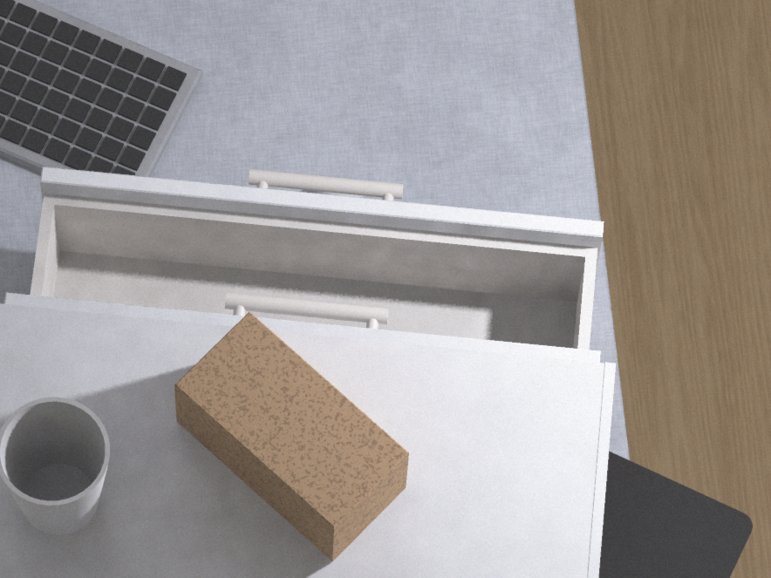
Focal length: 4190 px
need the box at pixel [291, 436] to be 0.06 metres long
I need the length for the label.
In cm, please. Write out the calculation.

Distance ~ 268.0 cm
Edge pixels: (203, 356), (379, 514)
Apparent size = sqrt((379 - 203)**2 + (514 - 356)**2) = 237 px
True size = distance * apparent size / focal length = 268.0 * 237 / 4190 = 15.2 cm
